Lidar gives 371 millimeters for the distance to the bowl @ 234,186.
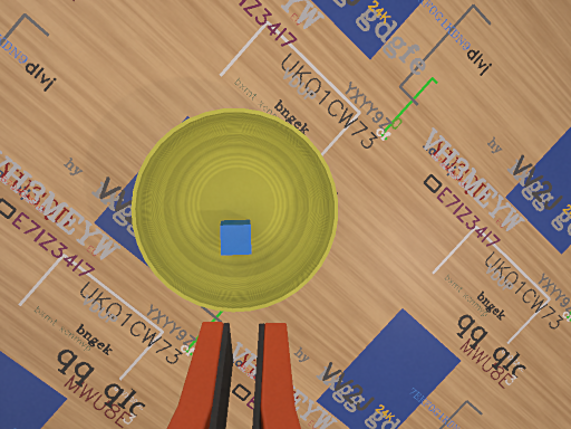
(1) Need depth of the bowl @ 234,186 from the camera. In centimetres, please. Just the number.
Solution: 37.1
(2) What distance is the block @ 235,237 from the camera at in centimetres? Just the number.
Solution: 35.2
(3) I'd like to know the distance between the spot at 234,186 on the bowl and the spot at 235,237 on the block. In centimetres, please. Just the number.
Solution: 4.5
